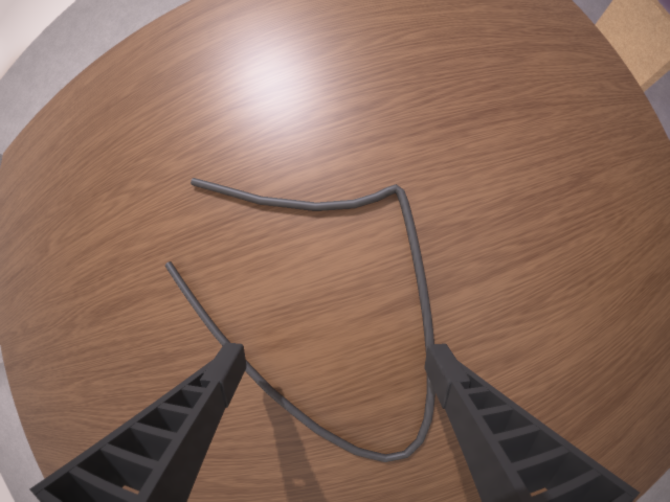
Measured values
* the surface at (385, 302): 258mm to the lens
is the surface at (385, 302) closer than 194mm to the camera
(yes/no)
No.
